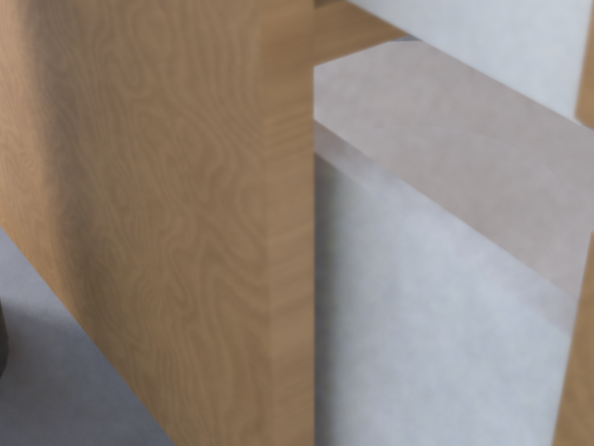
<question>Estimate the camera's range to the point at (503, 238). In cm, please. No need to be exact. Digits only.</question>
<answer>36</answer>
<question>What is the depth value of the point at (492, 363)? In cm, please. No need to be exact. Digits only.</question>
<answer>19</answer>
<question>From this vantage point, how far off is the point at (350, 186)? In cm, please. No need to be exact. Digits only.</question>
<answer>21</answer>
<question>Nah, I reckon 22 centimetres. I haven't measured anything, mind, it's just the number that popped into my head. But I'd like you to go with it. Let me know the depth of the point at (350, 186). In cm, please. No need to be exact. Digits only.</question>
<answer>21</answer>
